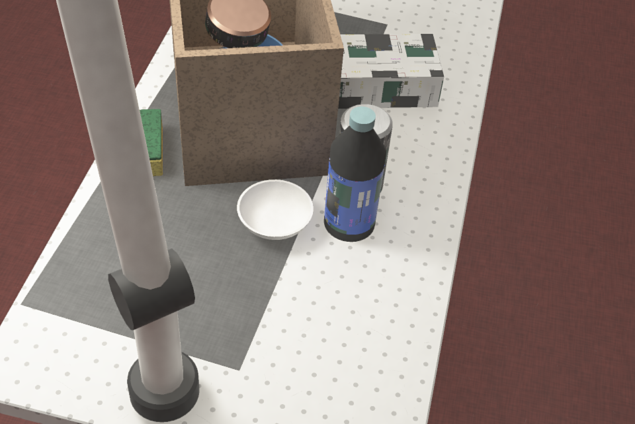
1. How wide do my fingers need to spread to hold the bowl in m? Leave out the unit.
0.097
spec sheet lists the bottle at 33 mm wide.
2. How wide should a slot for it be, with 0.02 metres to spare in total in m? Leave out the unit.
0.053
